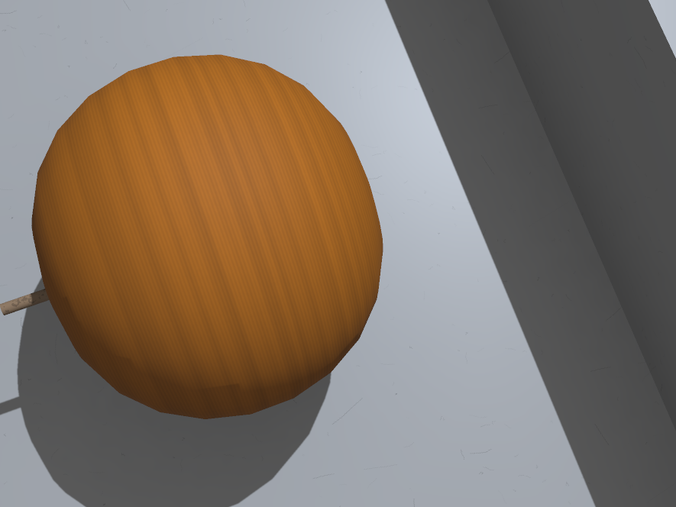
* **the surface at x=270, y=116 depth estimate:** 17.6 centimetres
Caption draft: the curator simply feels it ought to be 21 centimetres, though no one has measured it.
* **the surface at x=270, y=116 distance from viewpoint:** 17.6 centimetres
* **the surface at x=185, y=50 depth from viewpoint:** 25.3 centimetres
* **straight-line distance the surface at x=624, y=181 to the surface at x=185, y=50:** 11.6 centimetres
